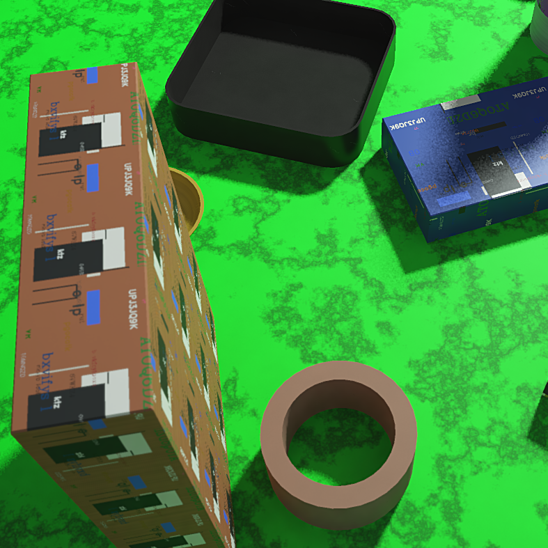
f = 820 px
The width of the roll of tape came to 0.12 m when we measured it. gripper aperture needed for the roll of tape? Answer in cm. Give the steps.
Physical size: about 12.0 cm (your figure)
No estimate is needed, so the answer is 12.0 cm.
